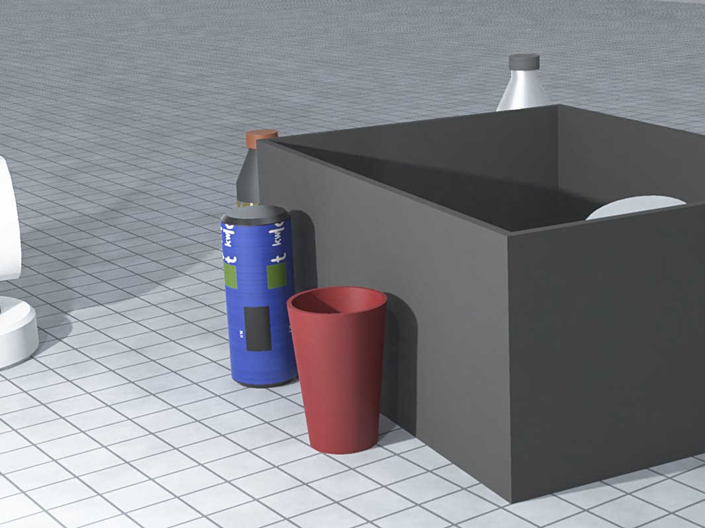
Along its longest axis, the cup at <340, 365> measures 11.6 centimetres.
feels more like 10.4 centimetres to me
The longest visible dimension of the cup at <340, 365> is 11.6 centimetres.
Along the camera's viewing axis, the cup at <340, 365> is 91.9 centimetres out.
